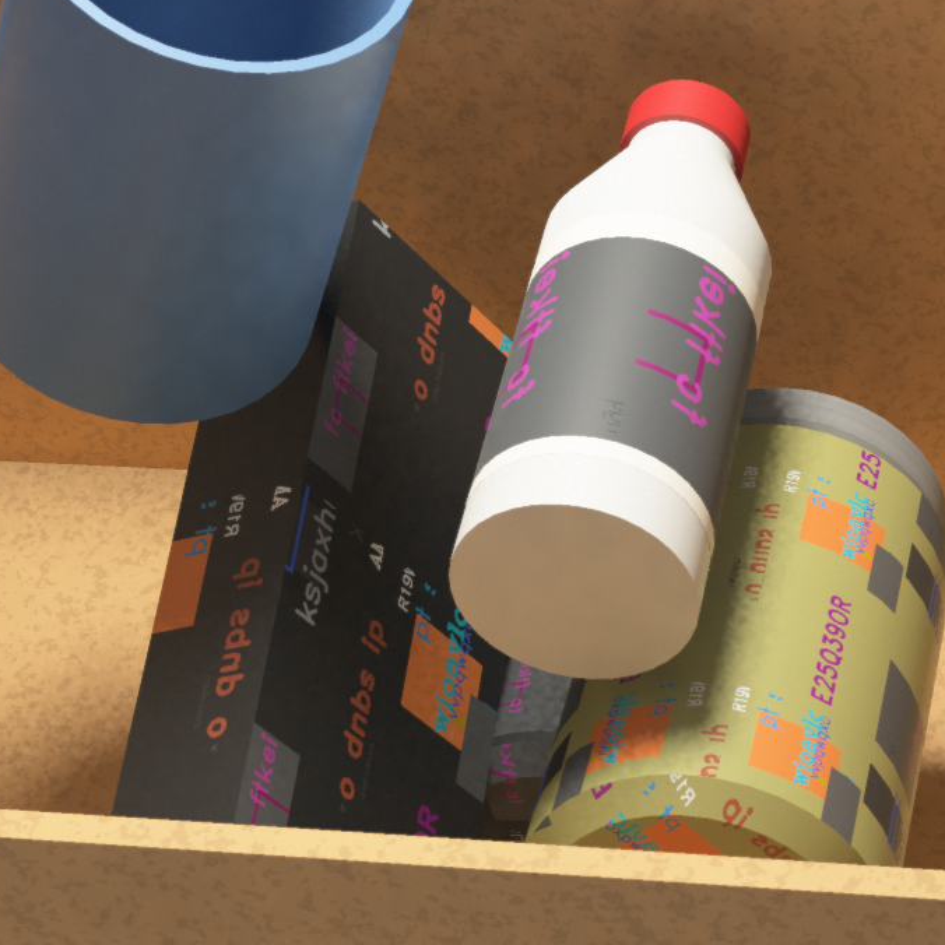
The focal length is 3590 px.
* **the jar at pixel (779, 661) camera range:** 783 mm
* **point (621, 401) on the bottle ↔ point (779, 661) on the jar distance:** 69 mm
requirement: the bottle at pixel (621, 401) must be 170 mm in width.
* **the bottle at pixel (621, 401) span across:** 52 mm
